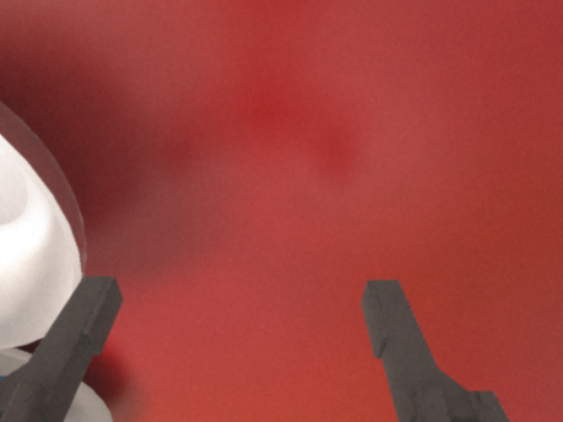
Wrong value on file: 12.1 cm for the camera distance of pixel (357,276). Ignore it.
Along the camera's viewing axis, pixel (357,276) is 20.2 cm out.
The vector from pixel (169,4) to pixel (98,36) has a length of 3 cm.
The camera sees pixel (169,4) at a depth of 13 cm.
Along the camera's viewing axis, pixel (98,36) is 13.5 cm out.
